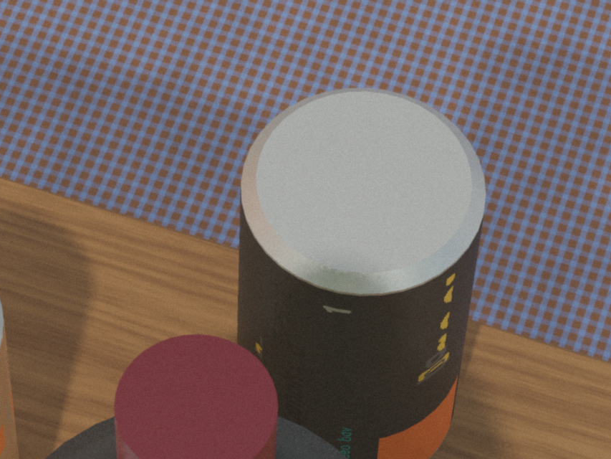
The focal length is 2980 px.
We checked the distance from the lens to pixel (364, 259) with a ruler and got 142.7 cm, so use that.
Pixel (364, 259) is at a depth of 142.7 cm.
